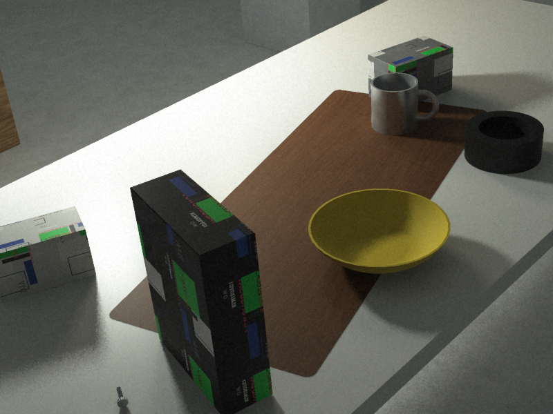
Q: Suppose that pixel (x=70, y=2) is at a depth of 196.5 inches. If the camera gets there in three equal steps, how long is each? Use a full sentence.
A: That would be 65.5 inches.
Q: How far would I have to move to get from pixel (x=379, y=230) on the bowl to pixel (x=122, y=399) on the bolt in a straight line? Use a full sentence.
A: The direct distance between pixel (x=379, y=230) on the bowl and pixel (x=122, y=399) on the bolt works out to 19.6 inches.
